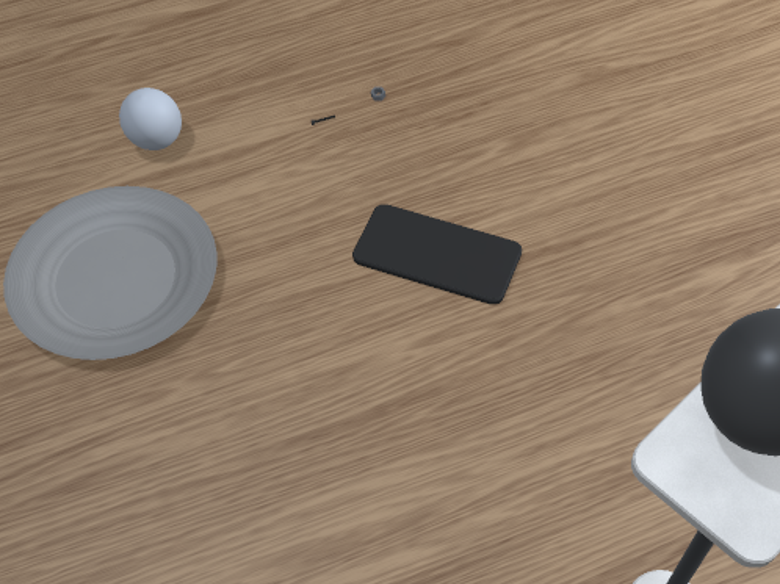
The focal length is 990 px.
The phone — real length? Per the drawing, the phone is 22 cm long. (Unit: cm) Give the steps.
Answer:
Real size: about 22.0 cm (your figure)
So the length is 22.0 cm.
